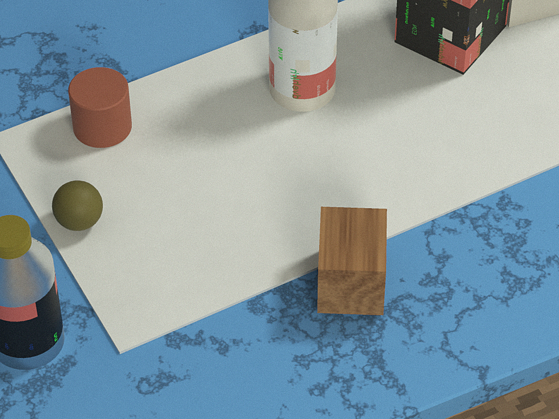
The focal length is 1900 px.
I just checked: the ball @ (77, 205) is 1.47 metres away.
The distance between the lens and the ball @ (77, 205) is 1.47 metres.
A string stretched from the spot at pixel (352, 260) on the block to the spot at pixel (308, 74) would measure 0.2 metres.
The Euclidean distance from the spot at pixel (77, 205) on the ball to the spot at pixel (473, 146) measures 0.33 metres.
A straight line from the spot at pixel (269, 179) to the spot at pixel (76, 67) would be 0.21 metres long.
